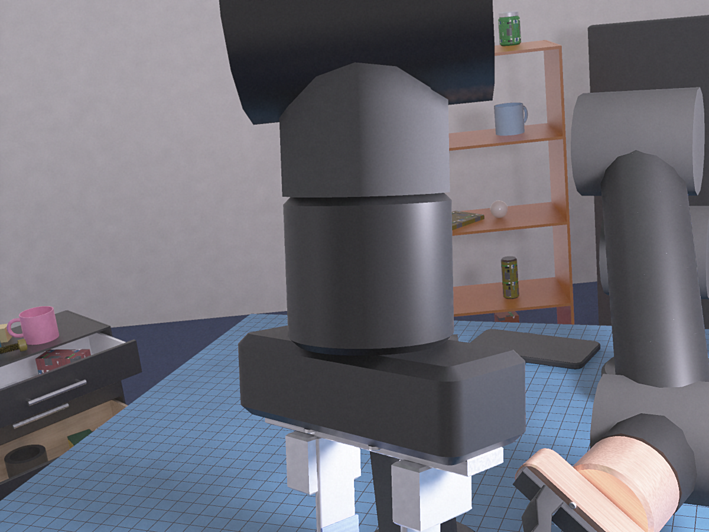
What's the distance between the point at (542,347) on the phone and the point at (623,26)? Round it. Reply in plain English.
A straight line from the point at (542,347) on the phone to the point at (623,26) would be 205 cm long.
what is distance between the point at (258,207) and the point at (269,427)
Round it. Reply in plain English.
The segment joining the point at (258,207) and the point at (269,427) has a length of 293 cm.
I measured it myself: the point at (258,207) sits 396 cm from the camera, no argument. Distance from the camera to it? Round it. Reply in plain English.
Relative to the camera, the point at (258,207) sits at a depth of 396 cm.
